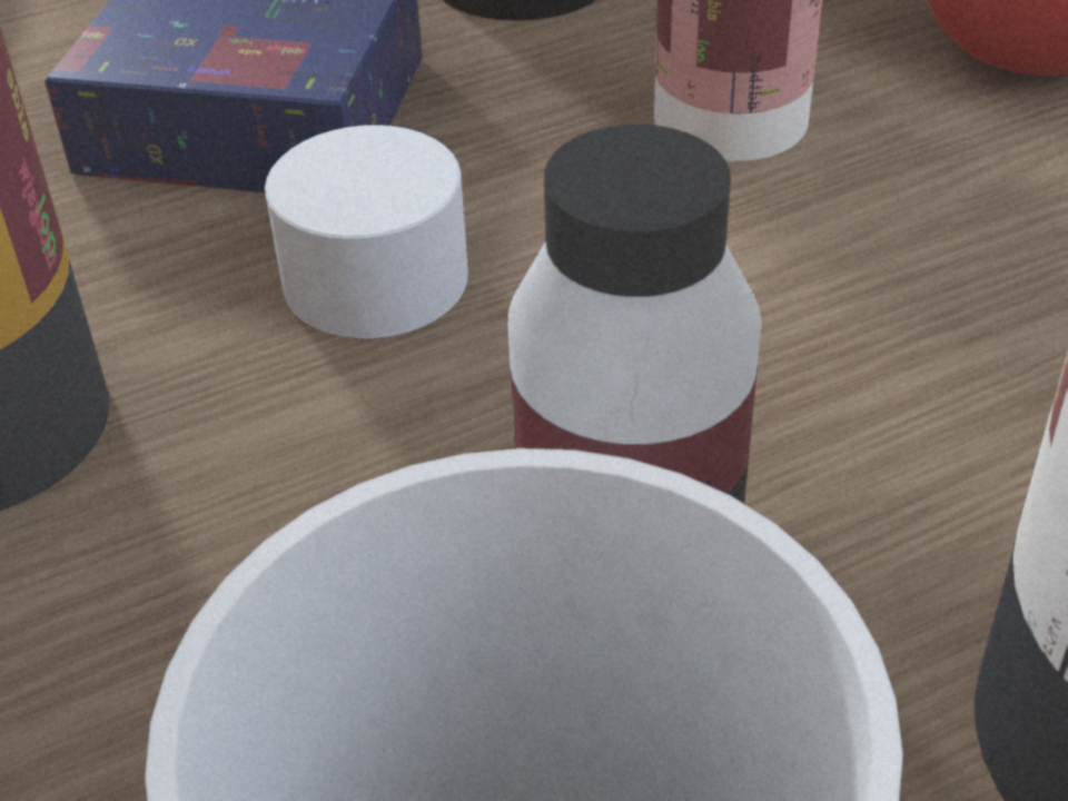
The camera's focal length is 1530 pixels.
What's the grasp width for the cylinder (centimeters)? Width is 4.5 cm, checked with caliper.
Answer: 4.5 cm wide.
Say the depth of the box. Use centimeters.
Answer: 39.6 cm from the camera.
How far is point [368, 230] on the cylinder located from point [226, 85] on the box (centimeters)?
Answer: I get 7.7 cm.
